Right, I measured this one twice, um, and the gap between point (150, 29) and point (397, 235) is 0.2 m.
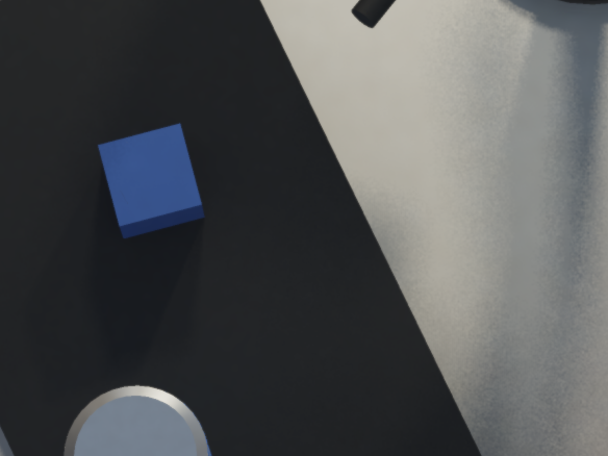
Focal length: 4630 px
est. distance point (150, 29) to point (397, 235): 0.2 m.
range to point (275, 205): 1.6 m.
